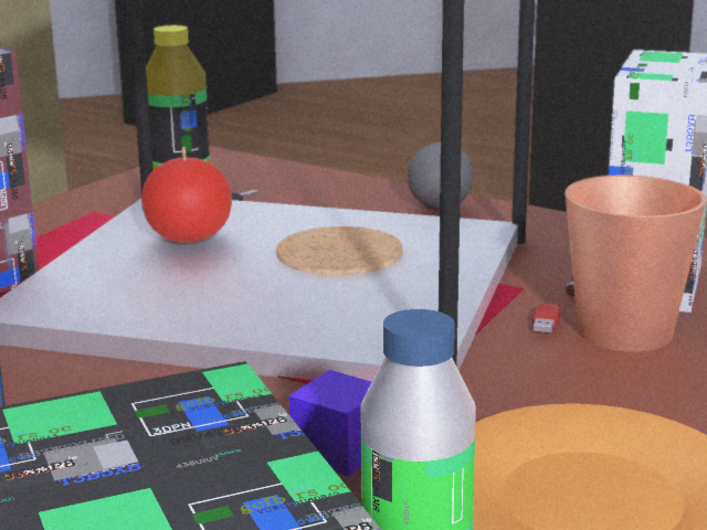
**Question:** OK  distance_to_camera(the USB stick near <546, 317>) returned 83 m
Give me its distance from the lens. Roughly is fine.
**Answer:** That 83 m doesn't fit this picture. I'd estimate 83 centimetres.

